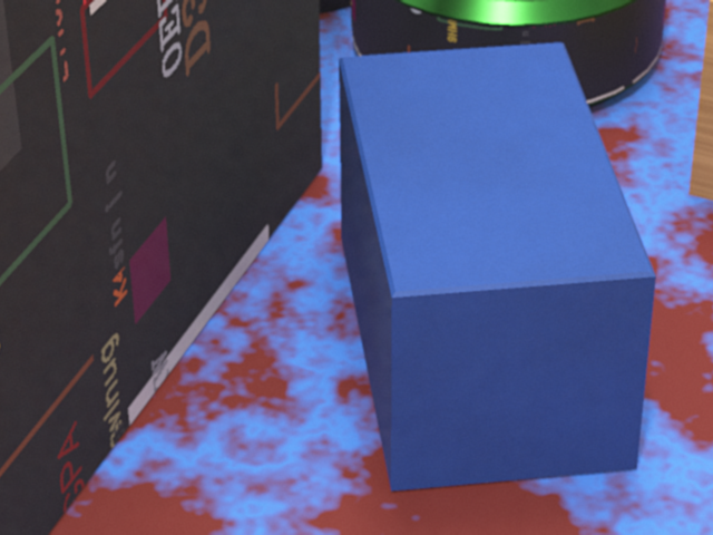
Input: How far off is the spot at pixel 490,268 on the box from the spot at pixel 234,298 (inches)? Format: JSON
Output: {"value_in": 3.7}
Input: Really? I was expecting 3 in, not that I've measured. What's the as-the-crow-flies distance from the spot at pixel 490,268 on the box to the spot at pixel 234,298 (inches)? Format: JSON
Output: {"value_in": 3.7}
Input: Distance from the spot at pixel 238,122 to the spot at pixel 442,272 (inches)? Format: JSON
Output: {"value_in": 3.2}
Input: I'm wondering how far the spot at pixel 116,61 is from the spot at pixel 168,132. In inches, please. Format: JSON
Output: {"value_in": 1.3}
